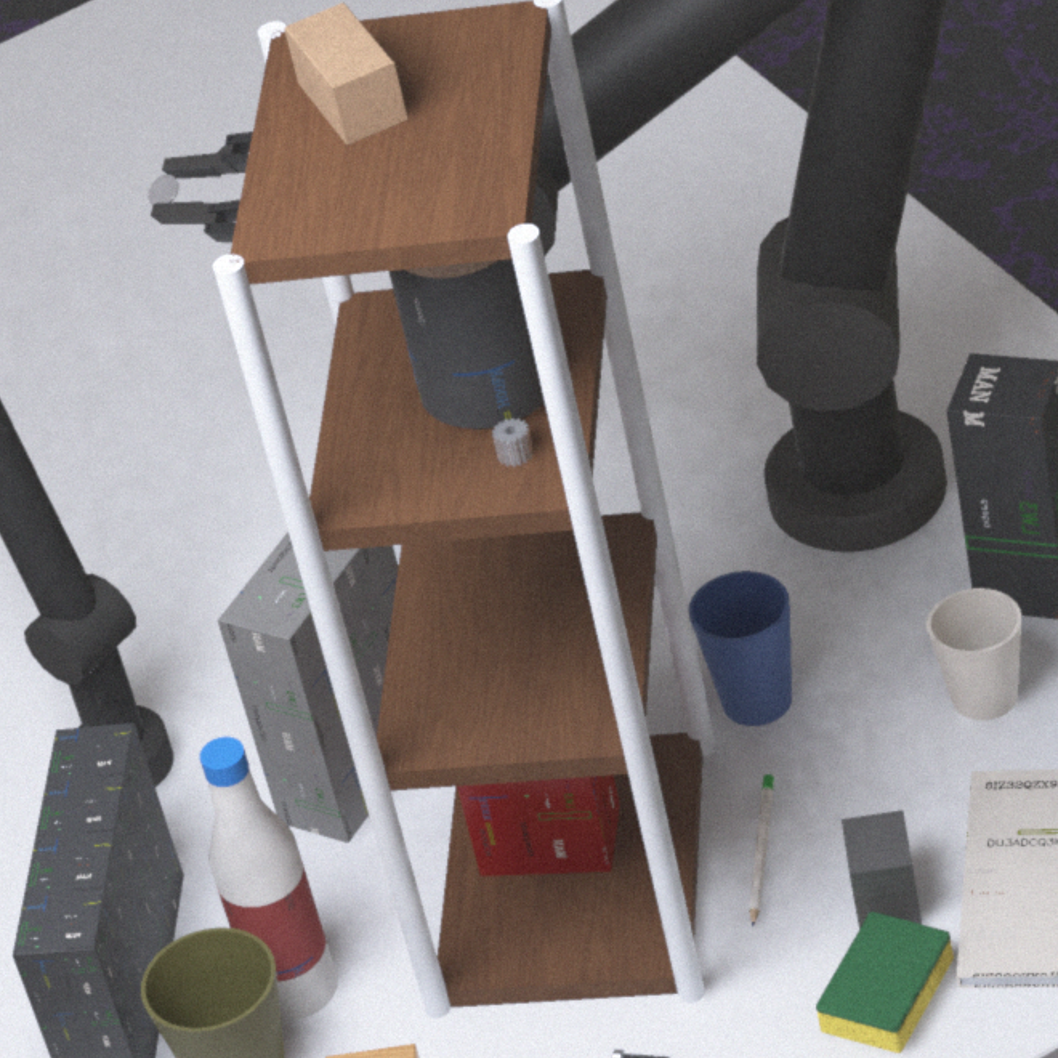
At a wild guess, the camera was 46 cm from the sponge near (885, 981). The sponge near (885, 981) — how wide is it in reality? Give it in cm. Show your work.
Distance from the camera ≈ 275.8 cm
Edge pixels: (843, 958), (927, 1005)
Span in pixels = √((927 - 843)² + (1005 - 958)²) = 96 px
Focal length ≈ 4200 px
True span = distance from the camera × span in pixels / focal length = 275.8 × 96 / 4200 = 6.3 cm
